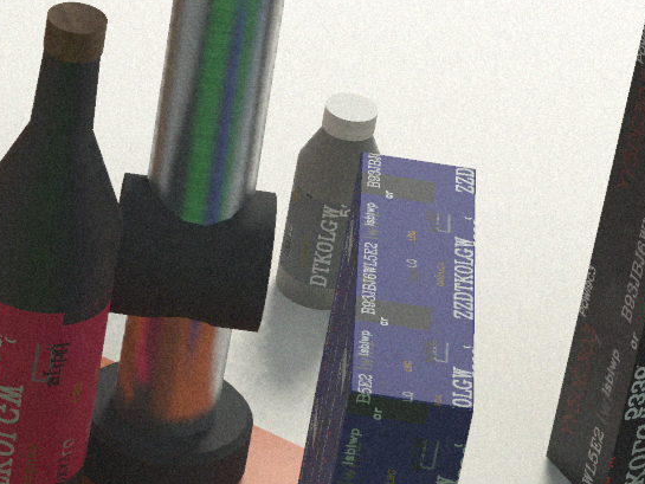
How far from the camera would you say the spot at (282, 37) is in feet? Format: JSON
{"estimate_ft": 9.4}
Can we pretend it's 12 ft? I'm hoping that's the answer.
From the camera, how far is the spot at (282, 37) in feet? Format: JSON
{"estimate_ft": 9.4}
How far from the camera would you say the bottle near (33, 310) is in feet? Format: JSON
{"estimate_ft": 7.6}
